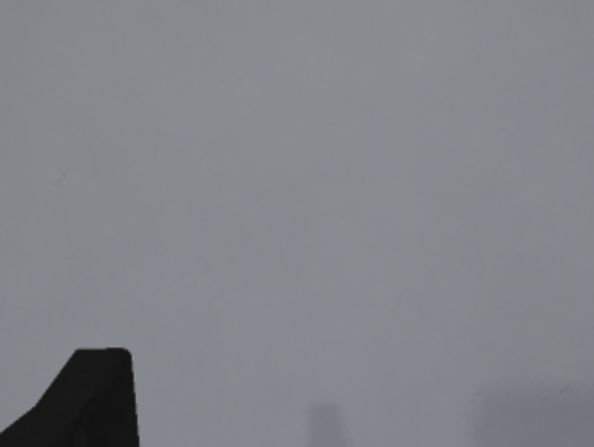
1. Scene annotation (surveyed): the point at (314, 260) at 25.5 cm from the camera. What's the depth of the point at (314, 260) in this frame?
You said it's 25.5 cm.
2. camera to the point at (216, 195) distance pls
It's 25.3 cm away.
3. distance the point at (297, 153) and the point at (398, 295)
I get 5.6 cm.
